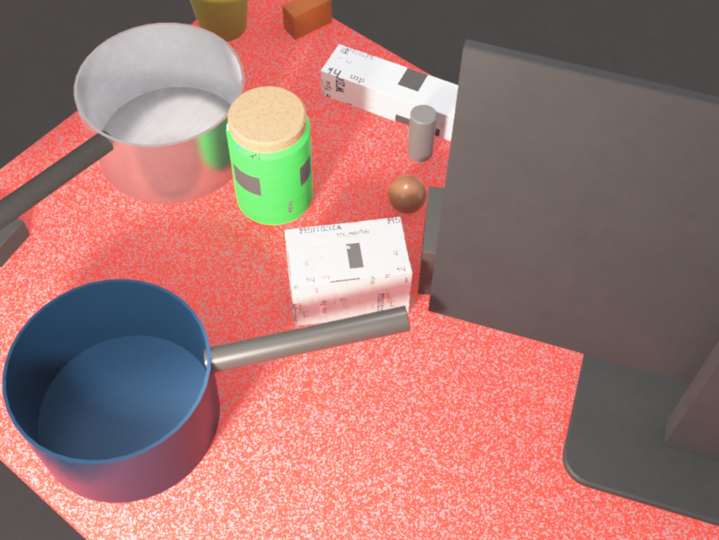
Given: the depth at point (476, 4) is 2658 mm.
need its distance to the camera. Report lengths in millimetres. 2658 mm
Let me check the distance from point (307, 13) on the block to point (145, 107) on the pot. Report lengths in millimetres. about 249 mm
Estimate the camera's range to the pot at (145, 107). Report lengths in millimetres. about 1248 mm
